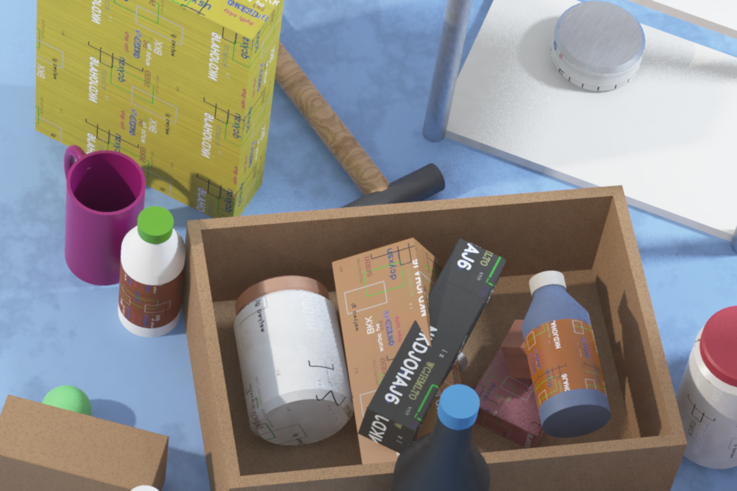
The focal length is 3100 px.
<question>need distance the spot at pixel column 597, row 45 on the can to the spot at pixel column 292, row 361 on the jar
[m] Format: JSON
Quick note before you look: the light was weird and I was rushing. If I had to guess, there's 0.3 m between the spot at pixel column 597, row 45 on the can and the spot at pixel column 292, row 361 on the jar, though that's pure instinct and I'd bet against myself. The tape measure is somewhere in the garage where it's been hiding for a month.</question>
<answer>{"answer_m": 0.5}</answer>
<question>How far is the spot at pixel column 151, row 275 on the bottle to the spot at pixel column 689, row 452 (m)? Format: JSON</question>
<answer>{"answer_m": 0.5}</answer>
